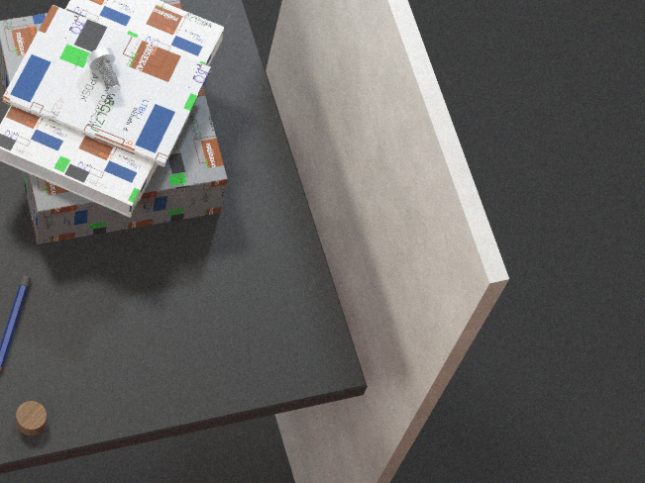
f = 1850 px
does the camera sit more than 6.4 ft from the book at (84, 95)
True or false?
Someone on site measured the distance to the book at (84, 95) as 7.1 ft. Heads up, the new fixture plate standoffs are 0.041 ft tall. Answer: true
